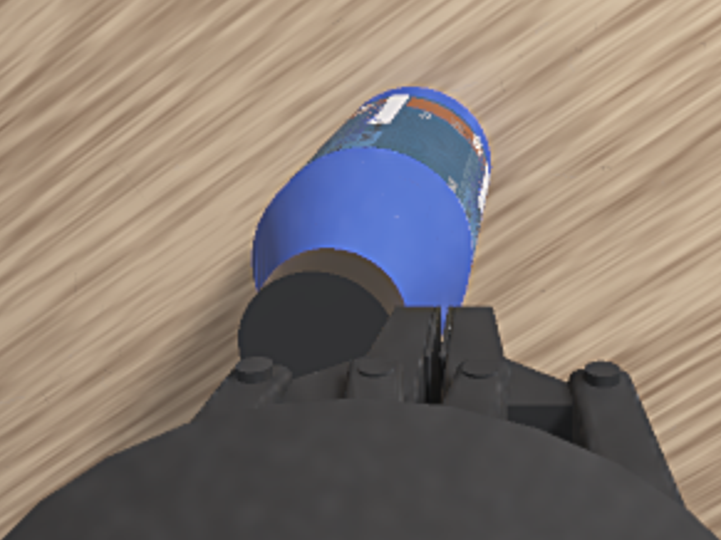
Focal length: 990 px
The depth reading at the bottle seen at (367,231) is 7.9 in.
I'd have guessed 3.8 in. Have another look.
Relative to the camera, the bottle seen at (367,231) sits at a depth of 7.9 in.
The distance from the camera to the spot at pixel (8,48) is 12.9 in.
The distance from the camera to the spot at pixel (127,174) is 13.2 in.
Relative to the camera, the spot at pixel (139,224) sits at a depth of 13.4 in.
